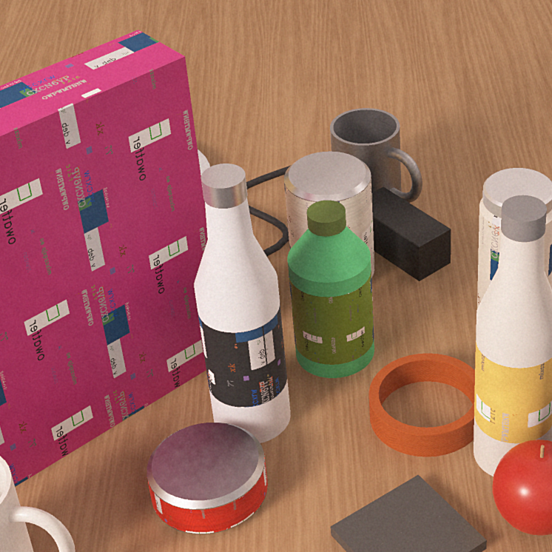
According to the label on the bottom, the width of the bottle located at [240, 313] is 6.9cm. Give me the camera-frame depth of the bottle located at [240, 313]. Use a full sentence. The distance between the lens and the bottle located at [240, 313] is 110.5cm.
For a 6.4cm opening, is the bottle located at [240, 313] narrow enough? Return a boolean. False
